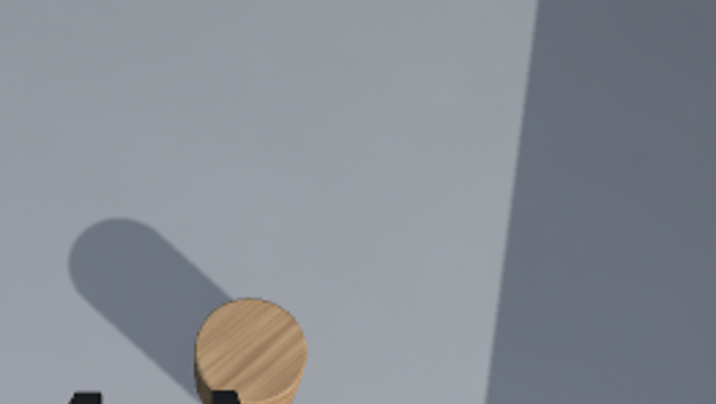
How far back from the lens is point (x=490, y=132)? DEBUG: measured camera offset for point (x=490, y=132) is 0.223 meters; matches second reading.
0.223 meters

